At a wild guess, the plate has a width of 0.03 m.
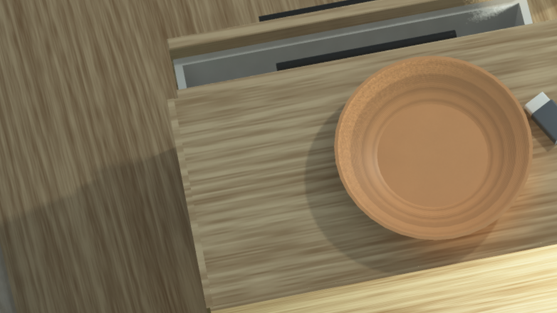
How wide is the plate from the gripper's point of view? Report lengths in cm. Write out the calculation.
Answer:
Depth ~ 160.7 cm
Edge pixels: (334, 147), (532, 147)
Apparent size = 532 - 334 = 198 px
Focal length ~ 1890 px
Real size = depth * apparent size / focal length = 160.7 * 198 / 1890 = 16.8 cm
